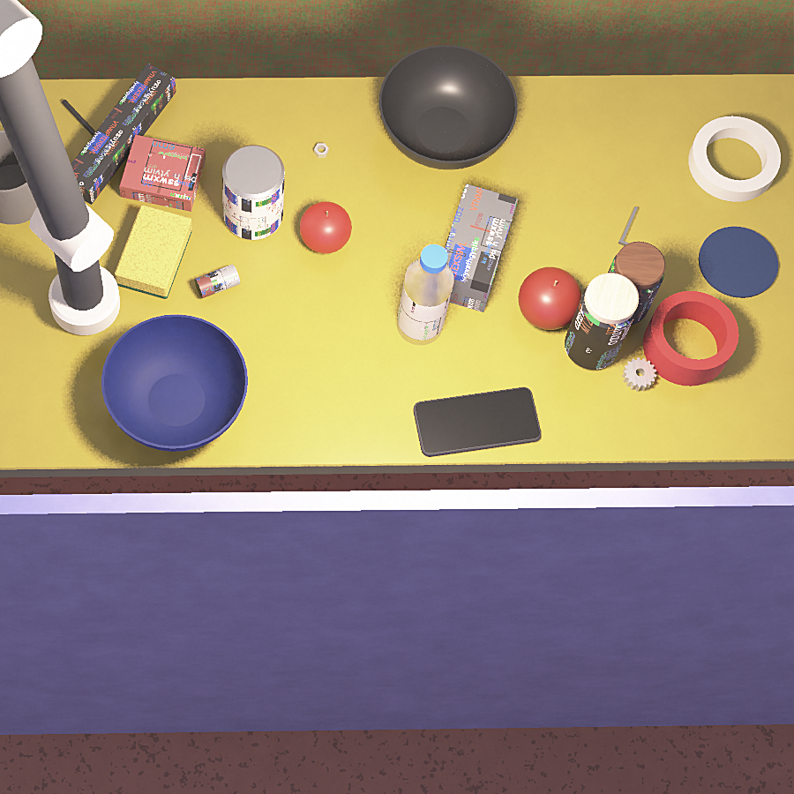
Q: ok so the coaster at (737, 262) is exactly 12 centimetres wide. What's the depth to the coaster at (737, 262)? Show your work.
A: Physical size ≈ 12.0 cm (given)
Endpoints: (699, 262), (777, 262)
Apparent size = 777 − 699 = 78 px
Focal length ≈ 1750 px
Depth = focal length × physical size ÷ apparent size = 1750 × 12.0 ÷ 78 = 269.2 cm
